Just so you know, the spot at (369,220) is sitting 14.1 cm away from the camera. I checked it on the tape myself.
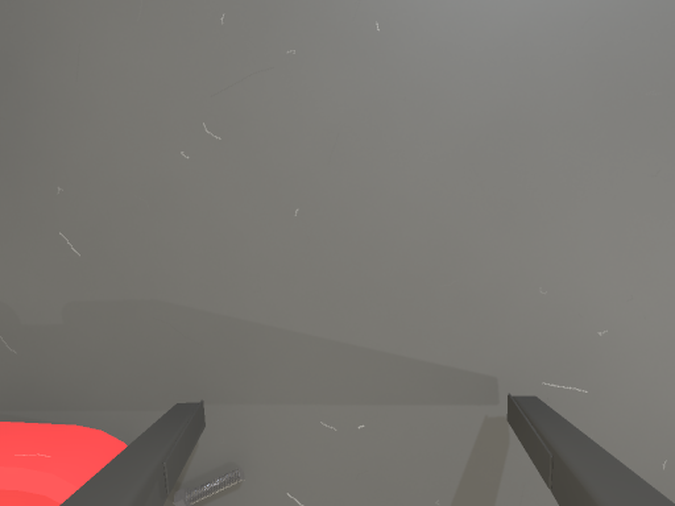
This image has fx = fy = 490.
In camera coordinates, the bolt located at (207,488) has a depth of 14.6 cm.
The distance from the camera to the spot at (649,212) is 13.8 cm.
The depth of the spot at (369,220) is 14.1 cm.
